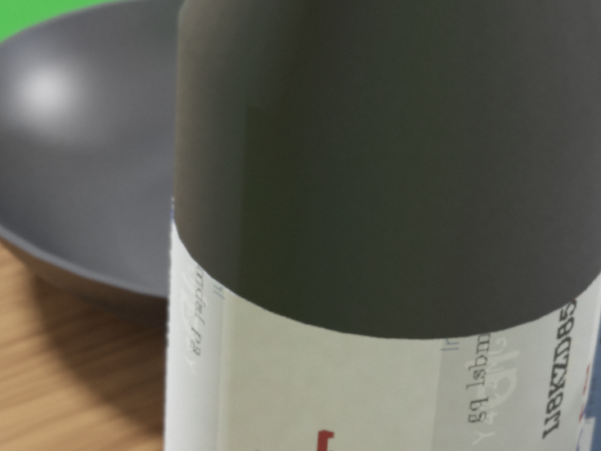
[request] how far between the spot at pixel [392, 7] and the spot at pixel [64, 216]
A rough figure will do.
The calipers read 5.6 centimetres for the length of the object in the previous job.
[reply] Estimated: 33 centimetres.
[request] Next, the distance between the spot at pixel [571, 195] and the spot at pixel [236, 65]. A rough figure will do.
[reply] About 6 centimetres, straight-line.
